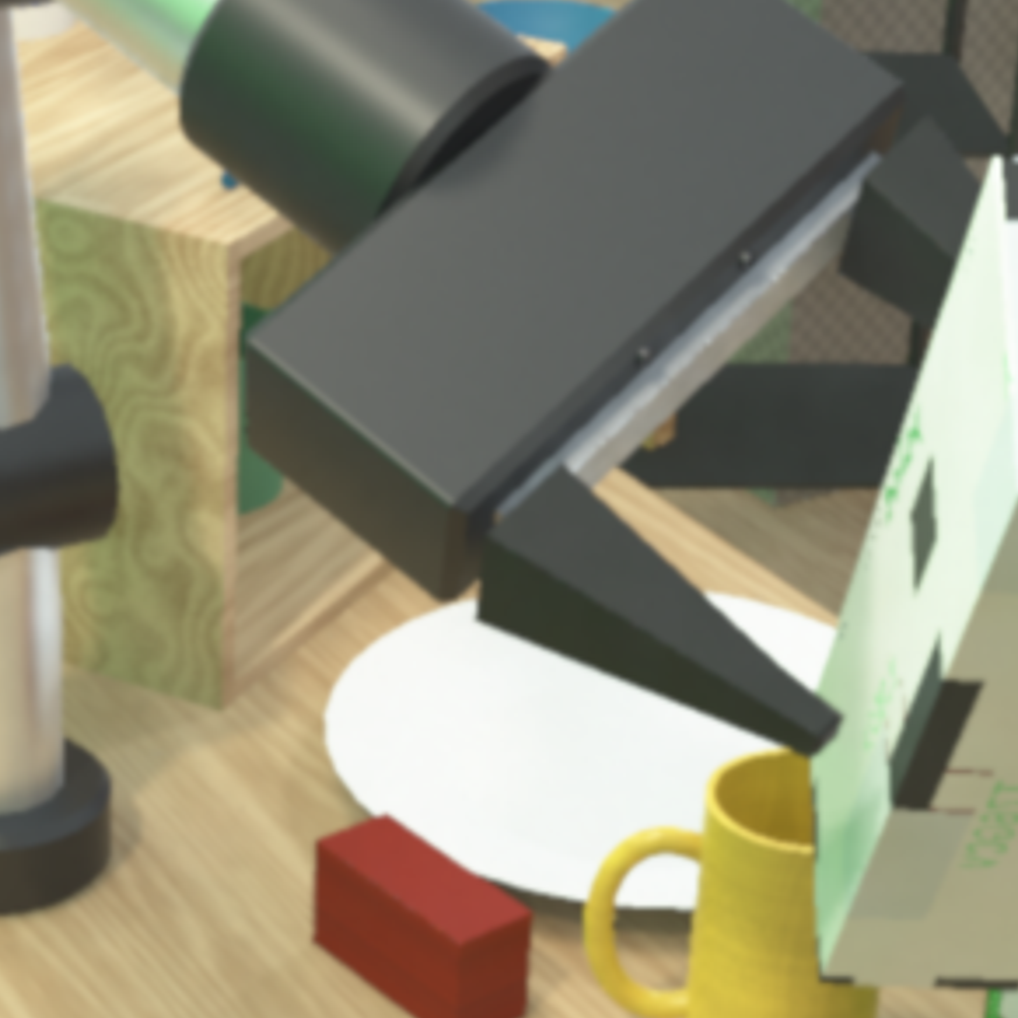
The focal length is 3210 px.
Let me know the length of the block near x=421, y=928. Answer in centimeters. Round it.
9 cm.
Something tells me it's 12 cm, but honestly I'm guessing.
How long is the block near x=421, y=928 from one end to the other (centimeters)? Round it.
9 cm.
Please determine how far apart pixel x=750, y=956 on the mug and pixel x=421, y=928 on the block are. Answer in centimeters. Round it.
12 cm.
